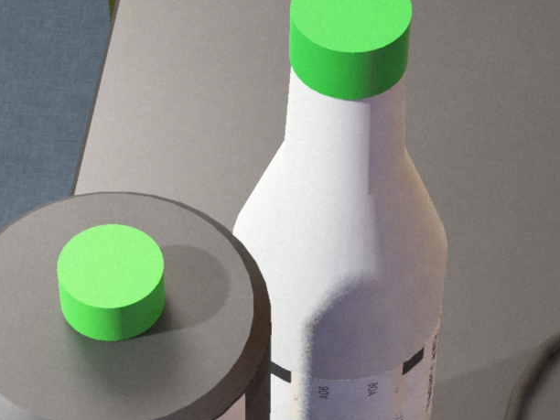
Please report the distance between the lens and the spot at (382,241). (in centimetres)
About 59 cm
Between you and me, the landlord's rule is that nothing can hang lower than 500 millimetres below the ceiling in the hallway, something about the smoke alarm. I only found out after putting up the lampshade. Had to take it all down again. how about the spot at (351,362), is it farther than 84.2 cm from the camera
No
